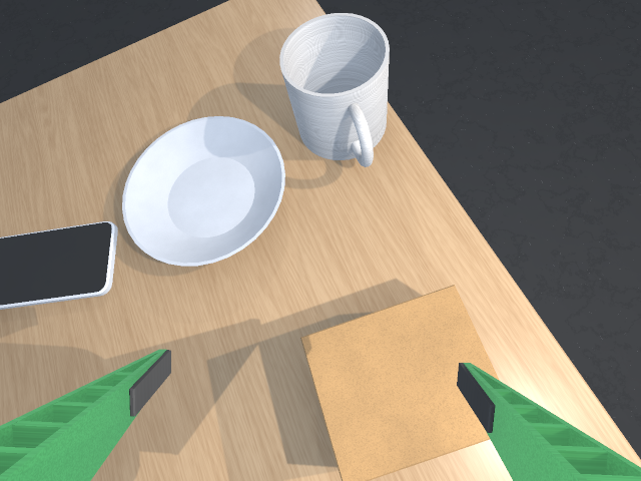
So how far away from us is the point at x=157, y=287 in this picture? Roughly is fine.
14 inches
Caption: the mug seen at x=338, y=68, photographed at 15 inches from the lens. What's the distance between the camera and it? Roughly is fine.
15 inches
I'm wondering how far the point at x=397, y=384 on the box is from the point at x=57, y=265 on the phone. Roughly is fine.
13 inches
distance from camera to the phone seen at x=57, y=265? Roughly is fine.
14 inches
